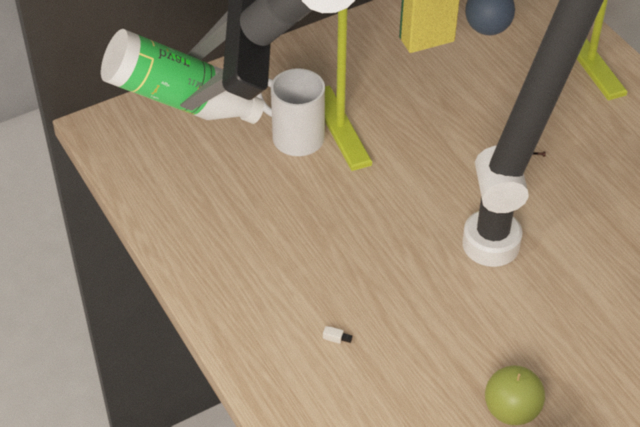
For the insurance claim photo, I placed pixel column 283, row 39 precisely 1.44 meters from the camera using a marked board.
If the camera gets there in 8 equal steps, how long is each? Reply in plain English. Going by the figure you gave, it's 0.18 meters.
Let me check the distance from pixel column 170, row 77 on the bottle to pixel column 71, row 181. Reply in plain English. The Euclidean distance from pixel column 170, row 77 on the bottle to pixel column 71, row 181 measures 0.44 meters.
